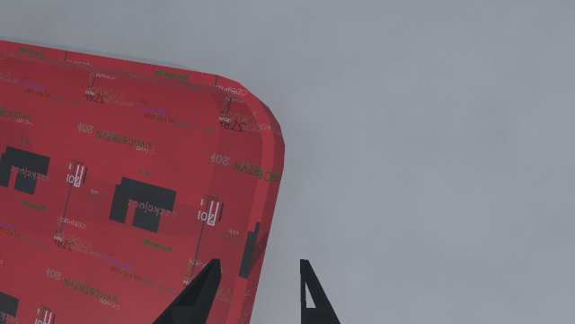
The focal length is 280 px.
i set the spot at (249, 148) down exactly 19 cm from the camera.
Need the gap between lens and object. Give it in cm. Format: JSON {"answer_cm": 19}
